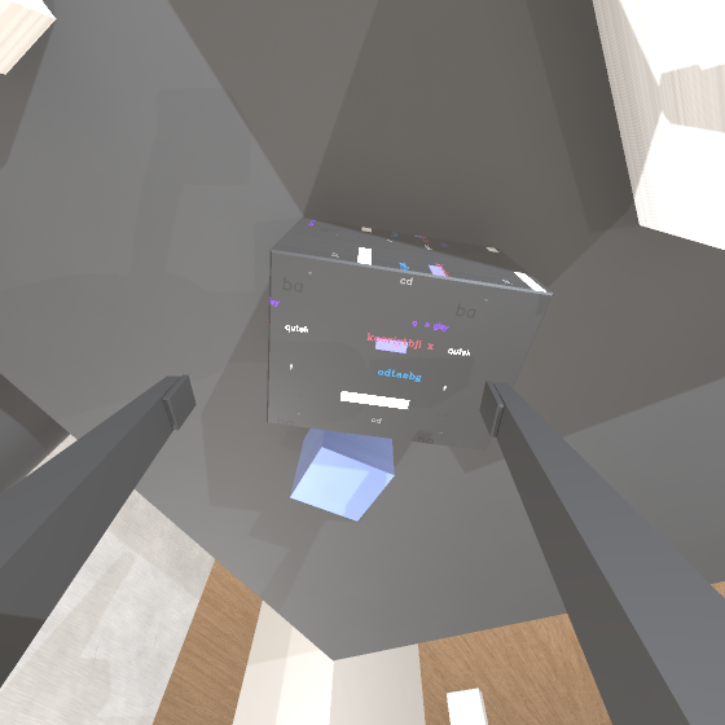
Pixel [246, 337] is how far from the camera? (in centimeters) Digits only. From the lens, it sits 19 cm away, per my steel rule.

19

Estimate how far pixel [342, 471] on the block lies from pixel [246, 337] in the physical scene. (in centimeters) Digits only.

8.4

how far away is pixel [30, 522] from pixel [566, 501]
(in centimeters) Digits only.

9.8

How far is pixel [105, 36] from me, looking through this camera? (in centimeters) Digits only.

13.1

